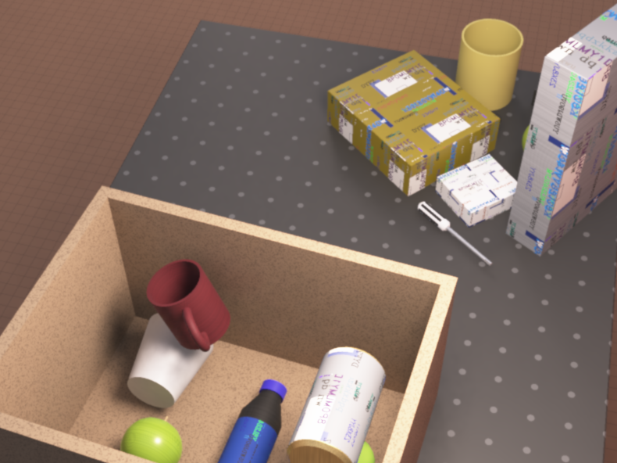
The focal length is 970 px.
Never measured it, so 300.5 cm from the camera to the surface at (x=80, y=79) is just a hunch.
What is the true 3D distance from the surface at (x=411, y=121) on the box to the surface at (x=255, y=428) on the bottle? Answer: 52.4 cm
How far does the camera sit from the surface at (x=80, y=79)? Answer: 248.6 cm
